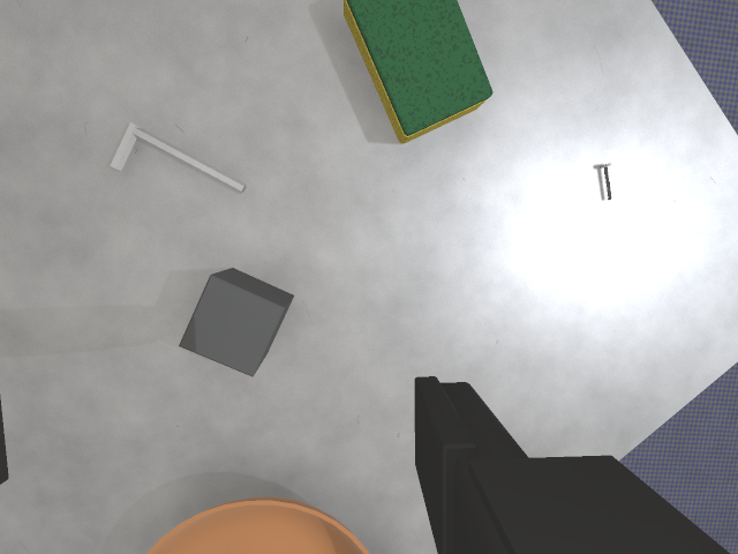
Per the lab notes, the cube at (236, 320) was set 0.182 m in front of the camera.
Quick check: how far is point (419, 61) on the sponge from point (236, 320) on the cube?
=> 0.16 m
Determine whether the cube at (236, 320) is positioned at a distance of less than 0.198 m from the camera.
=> Yes
